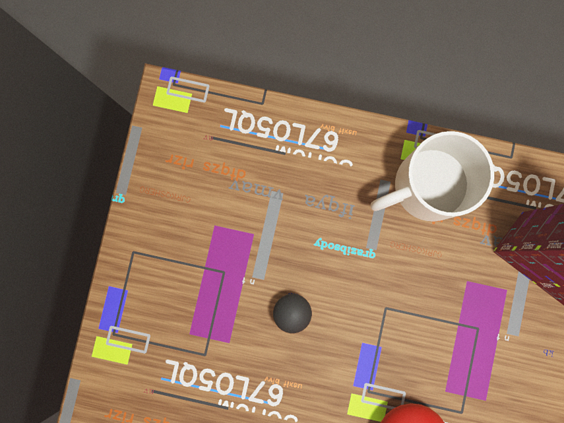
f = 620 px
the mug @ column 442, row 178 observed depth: 0.657 m.
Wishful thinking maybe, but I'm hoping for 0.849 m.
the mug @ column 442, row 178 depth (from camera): 0.657 m.
